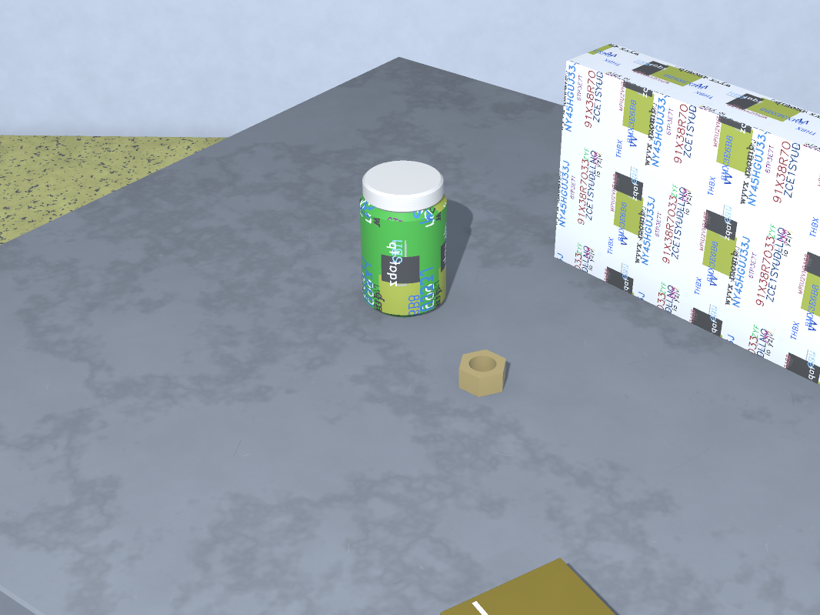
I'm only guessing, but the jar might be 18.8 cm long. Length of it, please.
12.1 cm
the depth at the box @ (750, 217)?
92.3 cm
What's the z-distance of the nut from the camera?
91.1 cm
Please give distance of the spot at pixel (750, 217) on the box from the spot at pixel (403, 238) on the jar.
25.8 cm
